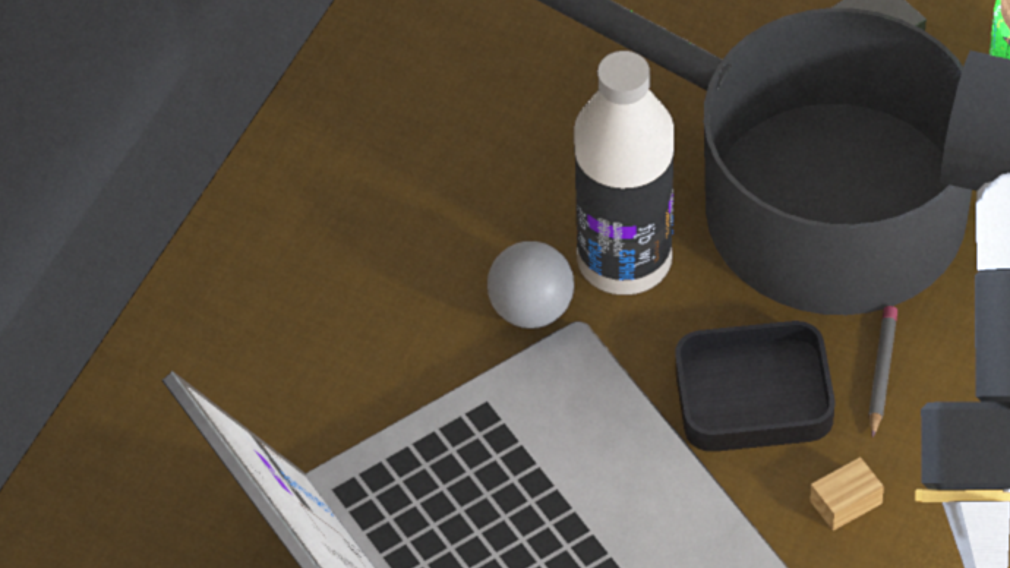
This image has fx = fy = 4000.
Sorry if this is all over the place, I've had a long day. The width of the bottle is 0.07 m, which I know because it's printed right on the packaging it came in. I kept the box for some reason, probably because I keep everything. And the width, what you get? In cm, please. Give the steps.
Real span ≈ 7.0 cm (as stated)
There's nothing to calculate: the width is 7.0 cm.
